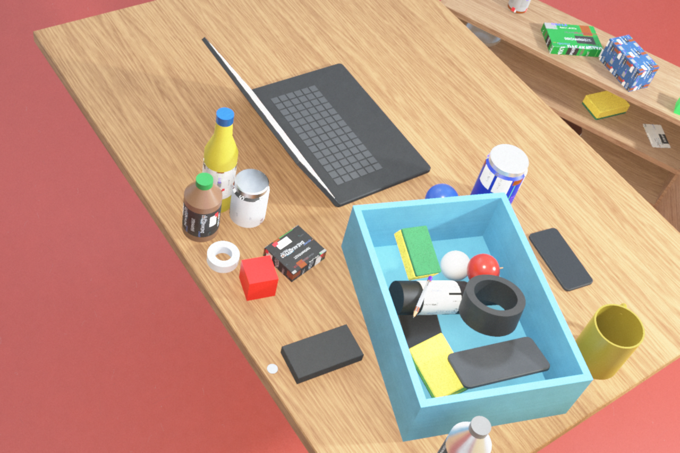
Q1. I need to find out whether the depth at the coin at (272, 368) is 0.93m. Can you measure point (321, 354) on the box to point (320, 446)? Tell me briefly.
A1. As the crow flies, point (321, 354) on the box to point (320, 446) is 0.16m.

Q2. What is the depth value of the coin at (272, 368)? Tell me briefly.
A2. The coin at (272, 368) sits 1.47m from the camera.

